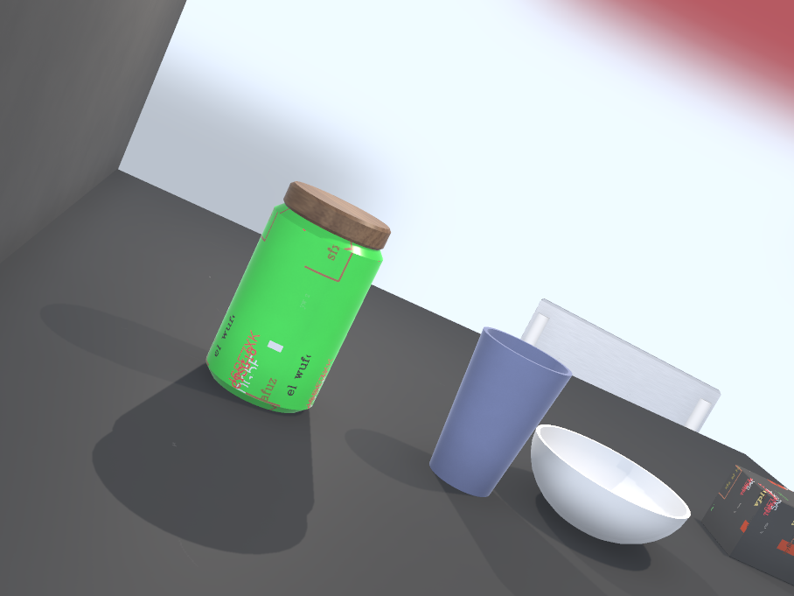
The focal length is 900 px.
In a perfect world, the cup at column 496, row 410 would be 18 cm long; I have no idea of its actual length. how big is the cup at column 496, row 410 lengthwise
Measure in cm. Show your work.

Distance from the camera ≈ 62.9 cm
Endpoints: (458, 489), (531, 344)
Apparent span = √((531 - 458)² + (489 - 344)²) = 162 px
True span = distance from the camera × apparent span / focal length = 62.9 × 162 / 900 = 11.3 cm
